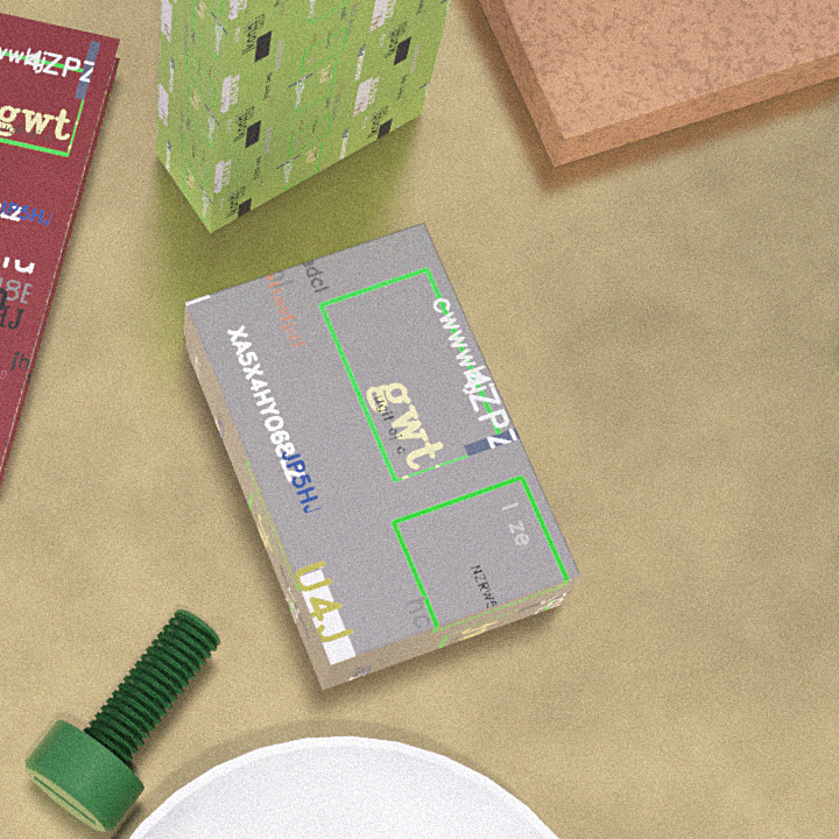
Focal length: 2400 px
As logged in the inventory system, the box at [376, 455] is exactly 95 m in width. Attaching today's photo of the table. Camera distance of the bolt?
Approximately 807 millimetres.

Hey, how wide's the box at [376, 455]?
95 m can't be right. It looks like about 95 millimetres.

